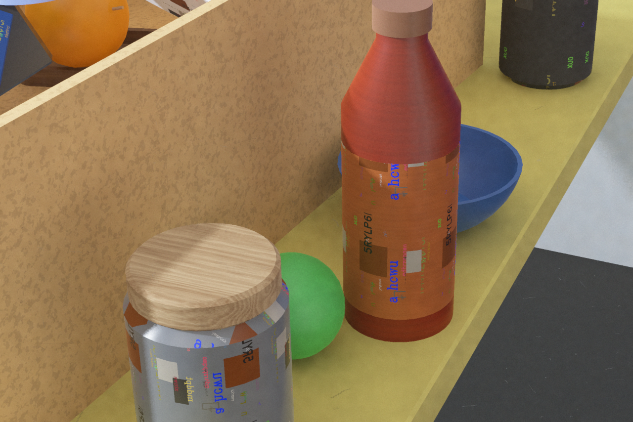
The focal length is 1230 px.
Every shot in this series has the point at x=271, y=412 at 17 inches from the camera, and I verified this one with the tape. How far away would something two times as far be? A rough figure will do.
It works out to 34 inches.

